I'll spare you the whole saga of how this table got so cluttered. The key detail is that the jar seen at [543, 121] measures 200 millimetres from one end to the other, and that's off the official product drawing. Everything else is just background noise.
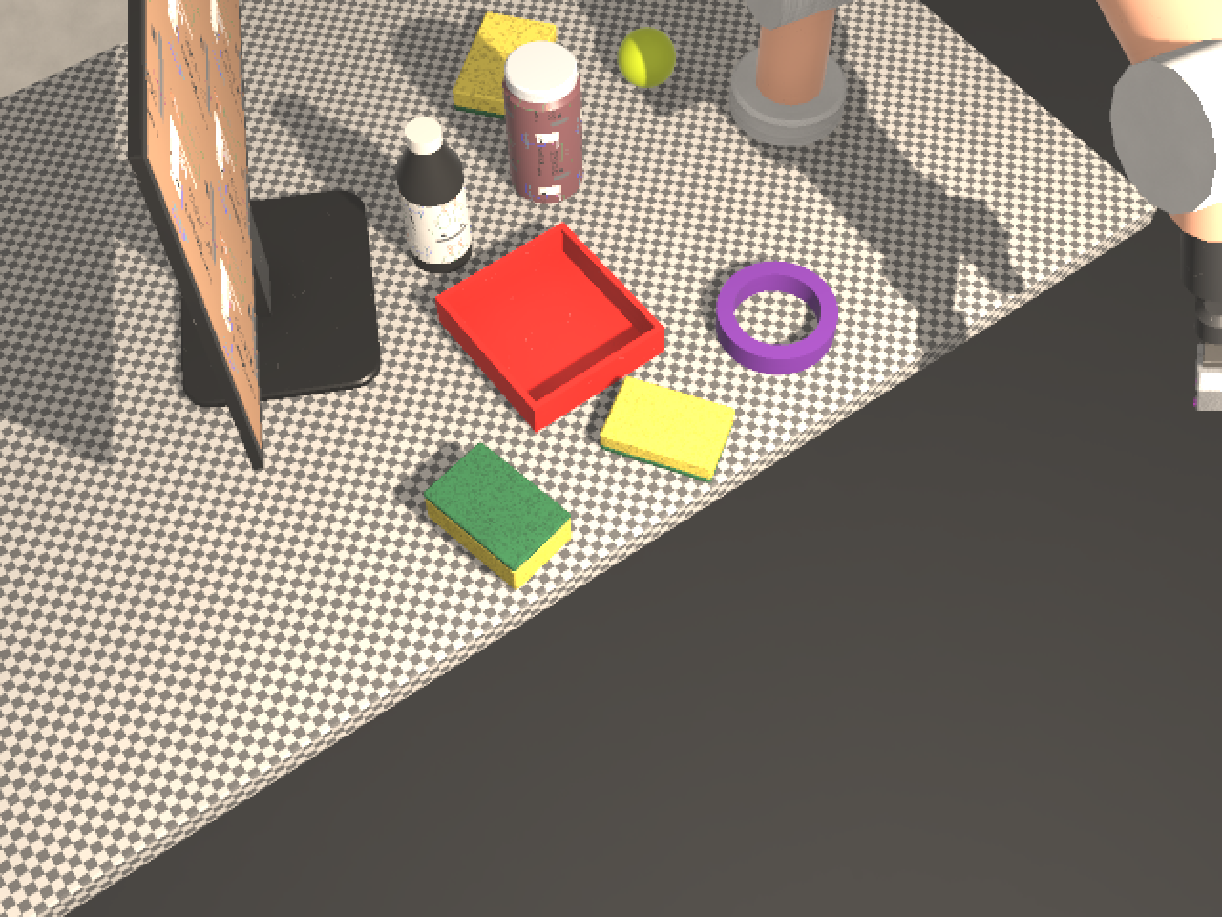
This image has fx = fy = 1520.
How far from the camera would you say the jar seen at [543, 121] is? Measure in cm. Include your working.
Actual span ≈ 20.0 cm (given)
Opposite edges: (538, 42), (547, 200)
Apparent span = √((547 - 538)² + (200 - 42)²) = 158 px
Distance = focal length · actual span / apparent span = 1520 · 20.0 / 158 = 192.4 cm
